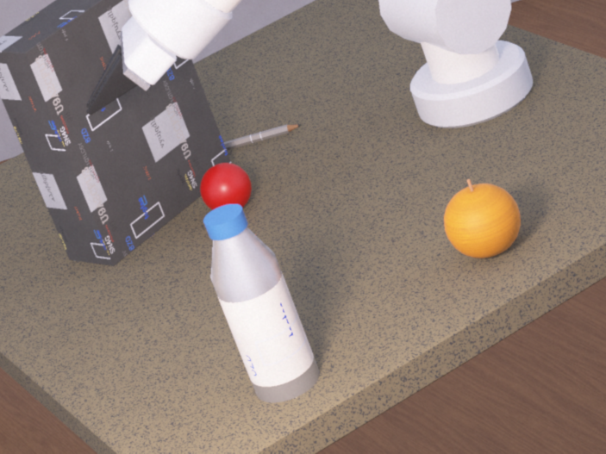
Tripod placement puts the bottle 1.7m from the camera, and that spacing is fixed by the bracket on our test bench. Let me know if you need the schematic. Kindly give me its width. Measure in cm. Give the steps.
Depth = 170.0 cm (your figure)
Endpoints: (225, 314), (288, 290)
Span in the image = sqrt((288 - 225)^2 + (314 - 290)^2) = 67 px
Focal length ≈ 2340 px
Physical span = depth * span in the image / focal length = 170.0 * 67 / 2340 = 4.9 cm
